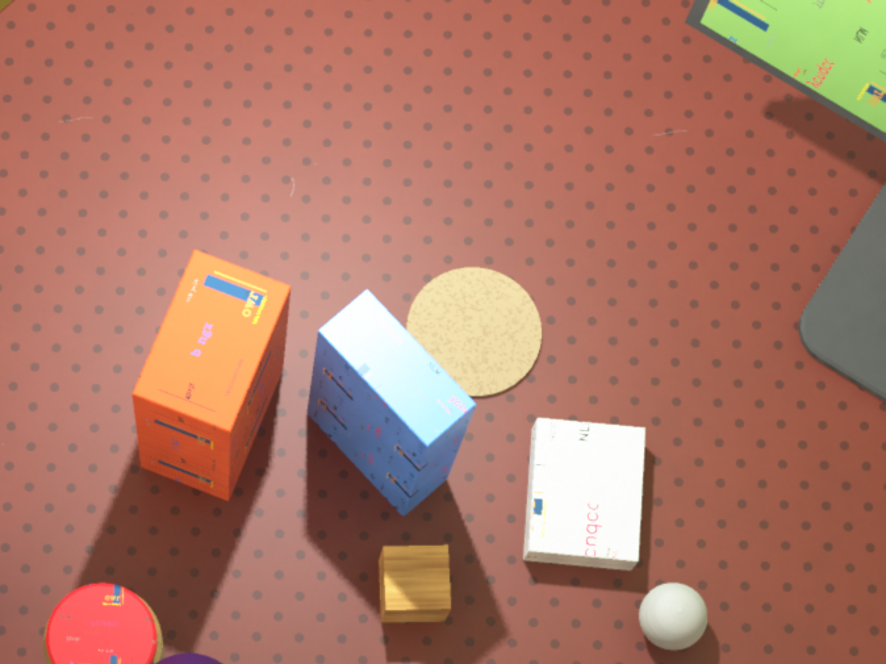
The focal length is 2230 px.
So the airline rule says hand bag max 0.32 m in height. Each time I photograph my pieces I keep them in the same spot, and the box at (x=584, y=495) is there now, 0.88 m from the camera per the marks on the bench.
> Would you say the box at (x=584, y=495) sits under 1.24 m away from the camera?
yes
